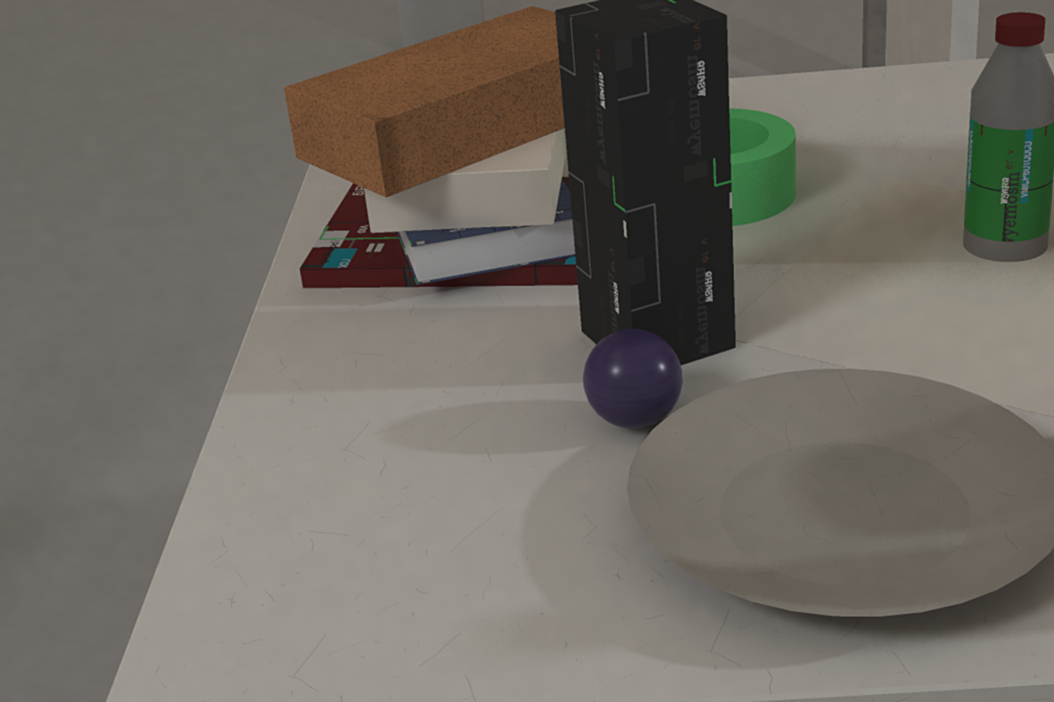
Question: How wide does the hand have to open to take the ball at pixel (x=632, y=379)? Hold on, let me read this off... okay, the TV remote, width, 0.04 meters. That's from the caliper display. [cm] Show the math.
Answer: Distance: about 84.6 cm
Opposite edges: (582, 378), (681, 378)
Span in the image = 681 - 582 = 99 px
Focal length: about 1510 px
Real span = distance * span in the image / focal length = 84.6 * 99 / 1510 = 5.5 cm
